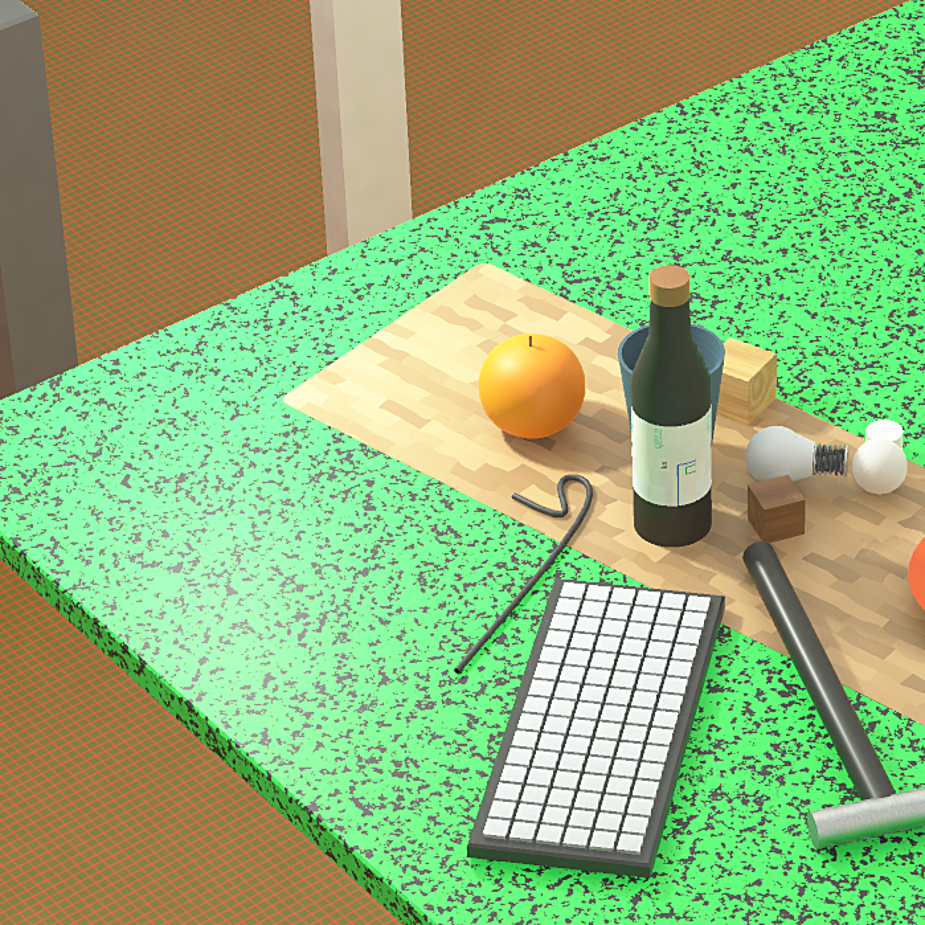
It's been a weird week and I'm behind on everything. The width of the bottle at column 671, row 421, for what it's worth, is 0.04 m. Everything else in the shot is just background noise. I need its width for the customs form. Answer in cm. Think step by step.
True size = 4.0 cm (given)
So the width is 4.0 cm.
